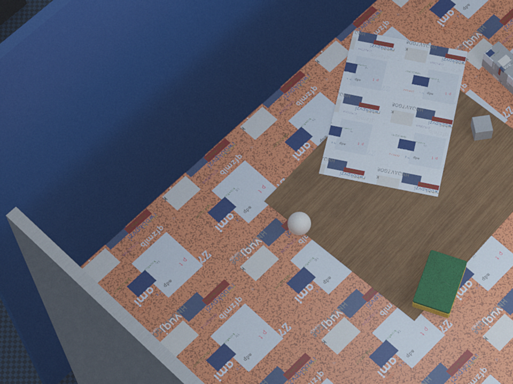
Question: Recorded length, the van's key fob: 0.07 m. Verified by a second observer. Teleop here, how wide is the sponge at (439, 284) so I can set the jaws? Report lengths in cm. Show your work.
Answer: Distance from the camera ≈ 264.2 cm
Endpoints: (421, 277), (457, 290)
Apparent size = √((457 - 421)² + (290 - 277)²) = 38 px
Focal length ≈ 1590 px
True size = distance from the camera · apparent size / focal length = 264.2 · 38 / 1590 = 6.3 cm
